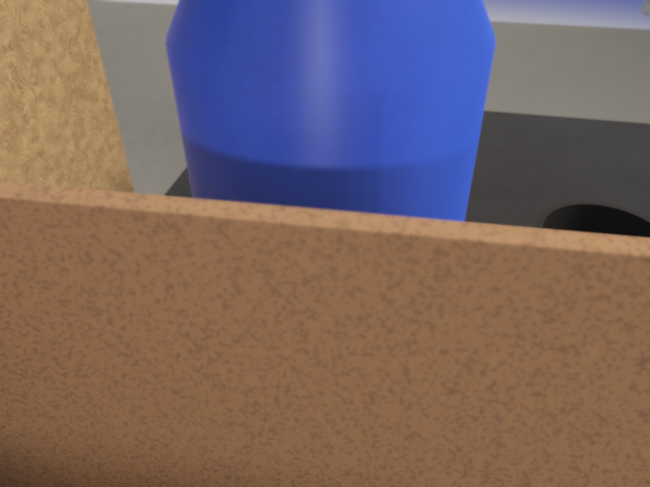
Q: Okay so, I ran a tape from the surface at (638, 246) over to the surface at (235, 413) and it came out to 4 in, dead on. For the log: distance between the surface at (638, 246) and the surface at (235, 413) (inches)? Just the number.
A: 4
